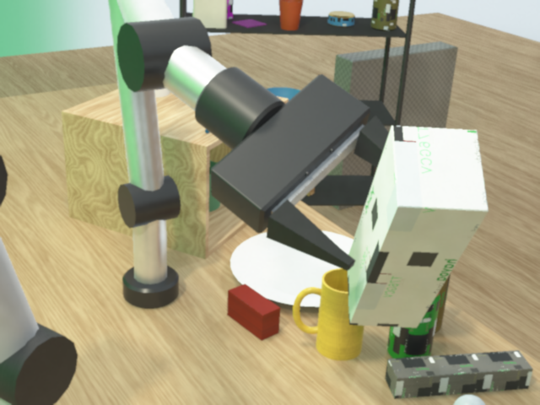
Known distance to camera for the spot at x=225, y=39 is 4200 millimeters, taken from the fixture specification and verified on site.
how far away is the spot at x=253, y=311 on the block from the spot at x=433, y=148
424 millimeters.

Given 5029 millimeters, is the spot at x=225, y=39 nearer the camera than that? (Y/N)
Y.

